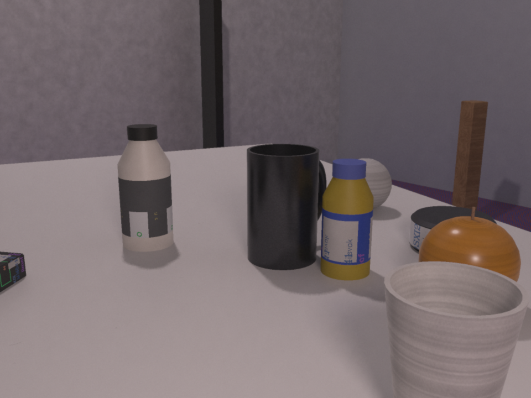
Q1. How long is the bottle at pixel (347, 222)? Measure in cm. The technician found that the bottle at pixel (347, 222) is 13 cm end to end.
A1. 13 cm.

